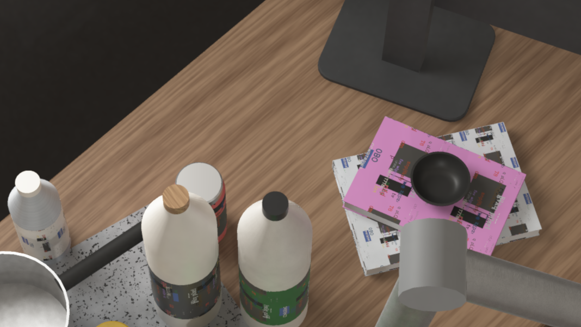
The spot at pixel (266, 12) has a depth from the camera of 224 centimeters.
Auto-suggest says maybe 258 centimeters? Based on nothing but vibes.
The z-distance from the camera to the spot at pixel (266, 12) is 224 centimeters.
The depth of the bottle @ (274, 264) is 182 centimeters.
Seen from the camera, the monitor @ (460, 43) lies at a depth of 221 centimeters.
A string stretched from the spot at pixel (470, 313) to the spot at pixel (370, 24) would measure 45 centimeters.
